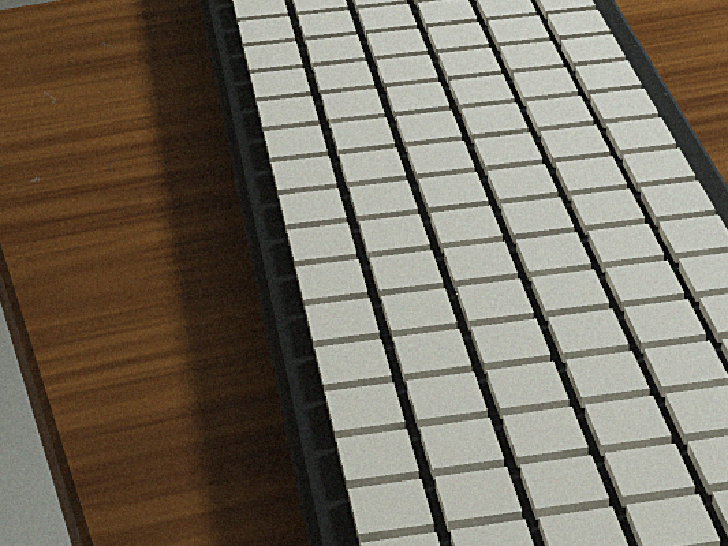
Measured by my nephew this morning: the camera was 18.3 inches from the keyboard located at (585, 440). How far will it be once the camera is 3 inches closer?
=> 15.3 inches
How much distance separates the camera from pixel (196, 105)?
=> 25.8 inches
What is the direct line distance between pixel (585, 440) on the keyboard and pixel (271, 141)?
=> 6.6 inches
